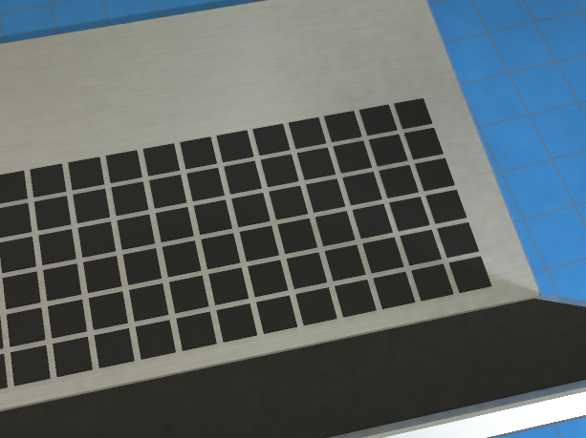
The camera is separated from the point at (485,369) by 30 cm.
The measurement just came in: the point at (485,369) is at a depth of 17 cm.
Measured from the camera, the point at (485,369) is 17 cm away.
